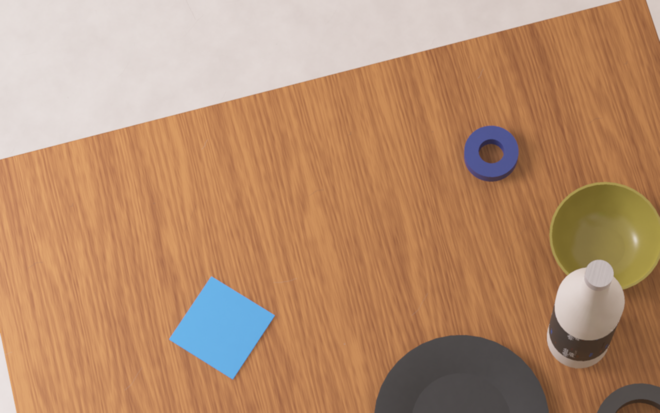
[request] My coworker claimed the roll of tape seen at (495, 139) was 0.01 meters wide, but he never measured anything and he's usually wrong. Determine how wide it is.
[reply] Approximately 0.07 meters.
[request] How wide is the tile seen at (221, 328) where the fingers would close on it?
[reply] Approximately 0.09 meters.
